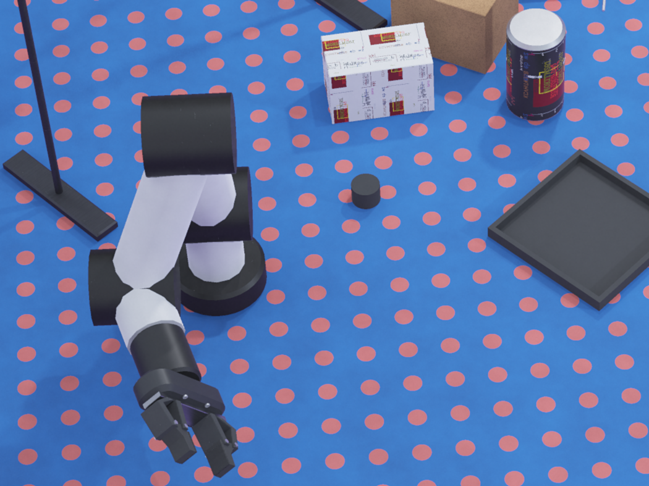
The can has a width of 0.06 m.
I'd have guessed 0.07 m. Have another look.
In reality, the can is 0.06 m wide.
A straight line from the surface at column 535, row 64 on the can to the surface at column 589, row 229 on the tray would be 0.19 m long.
